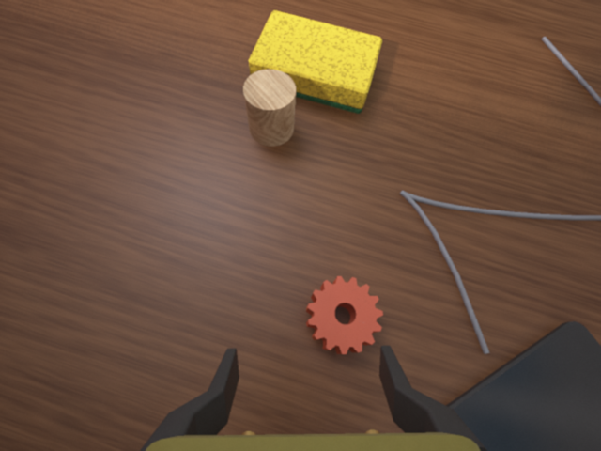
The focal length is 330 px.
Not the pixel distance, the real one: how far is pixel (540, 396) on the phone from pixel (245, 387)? Approx. 0.203 m
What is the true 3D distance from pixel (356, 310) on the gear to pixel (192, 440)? Approx. 0.159 m
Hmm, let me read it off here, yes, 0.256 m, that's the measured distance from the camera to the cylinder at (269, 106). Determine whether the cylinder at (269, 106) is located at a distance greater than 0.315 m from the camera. No
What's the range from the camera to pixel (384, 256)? Approx. 0.266 m
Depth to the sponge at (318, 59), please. Approx. 0.301 m
